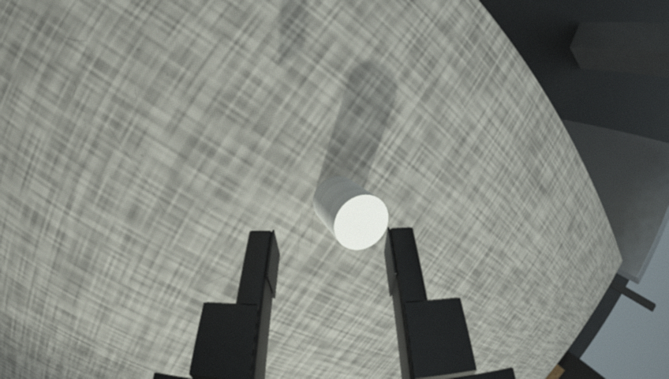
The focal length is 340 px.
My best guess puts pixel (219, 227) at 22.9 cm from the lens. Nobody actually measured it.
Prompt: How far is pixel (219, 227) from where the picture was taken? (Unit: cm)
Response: 18.2 centimeters

